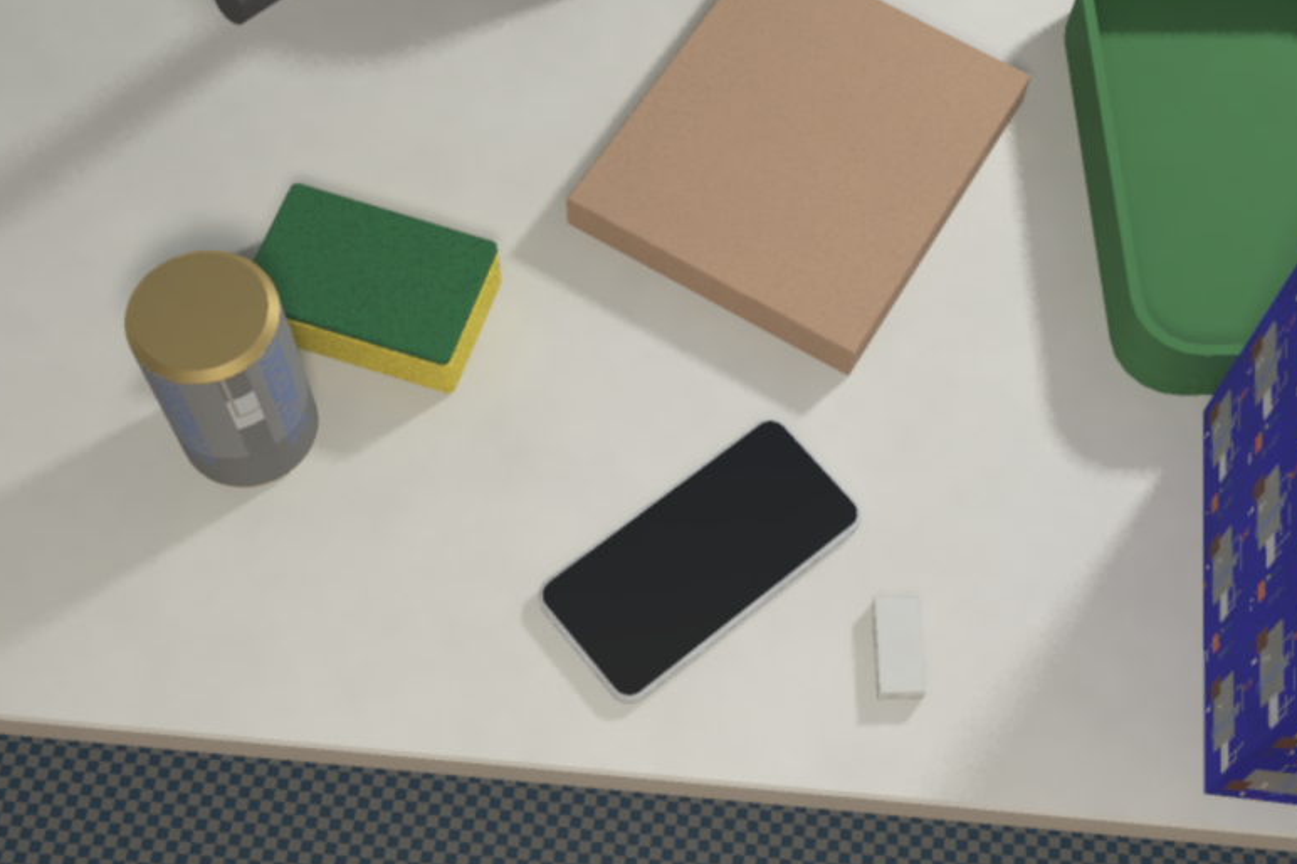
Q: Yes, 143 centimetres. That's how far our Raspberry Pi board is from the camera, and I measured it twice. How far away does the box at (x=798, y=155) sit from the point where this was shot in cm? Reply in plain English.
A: Its depth is about 98.2 cm.
